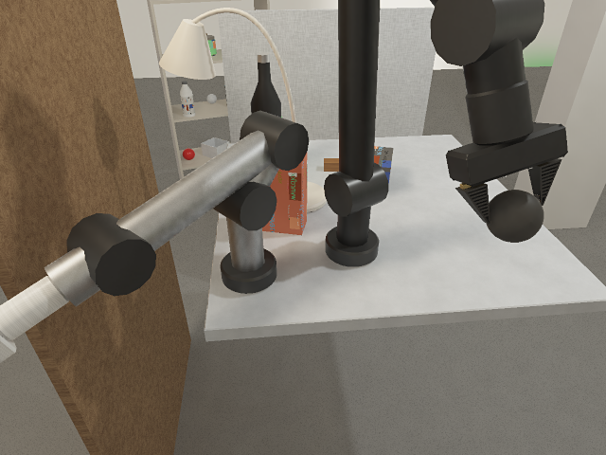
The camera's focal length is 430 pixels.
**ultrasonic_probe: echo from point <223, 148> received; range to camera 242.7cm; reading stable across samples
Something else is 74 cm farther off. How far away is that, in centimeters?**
316.7

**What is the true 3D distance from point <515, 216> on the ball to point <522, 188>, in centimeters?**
211.9

